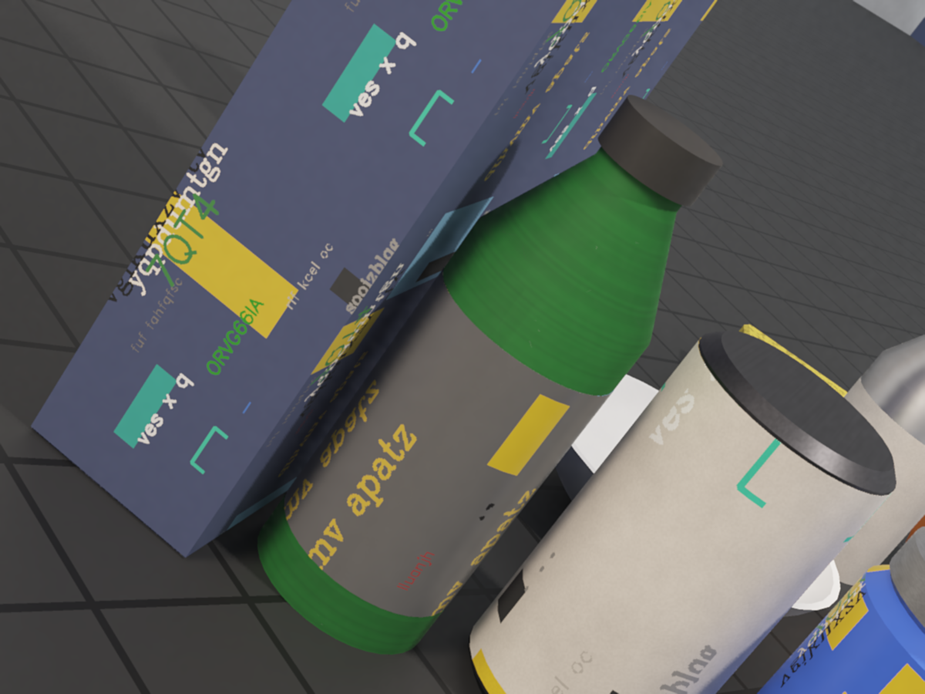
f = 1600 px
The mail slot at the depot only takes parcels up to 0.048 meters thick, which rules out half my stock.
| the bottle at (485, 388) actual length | 0.167 meters |
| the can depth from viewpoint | 0.419 meters |
